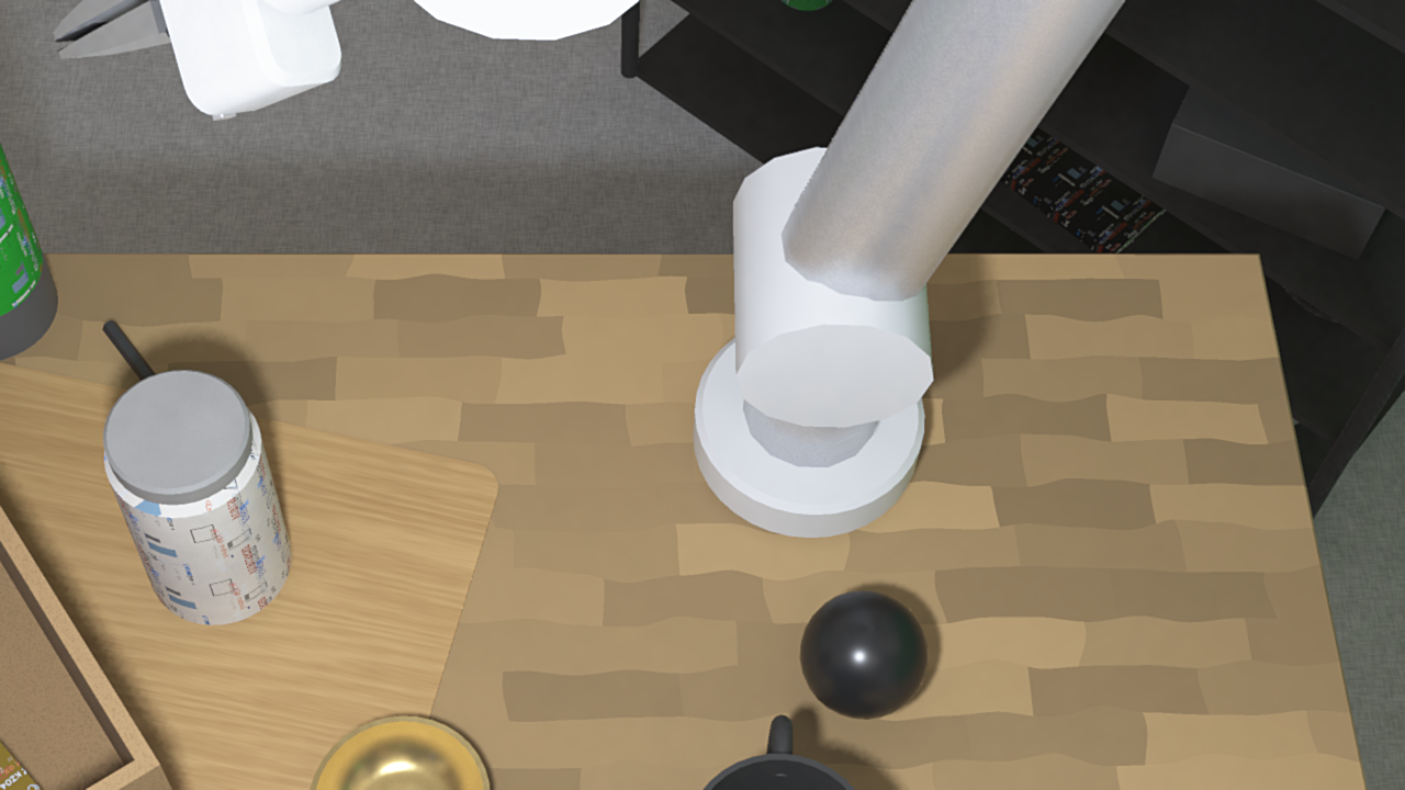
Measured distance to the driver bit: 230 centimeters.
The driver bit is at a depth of 230 centimeters.
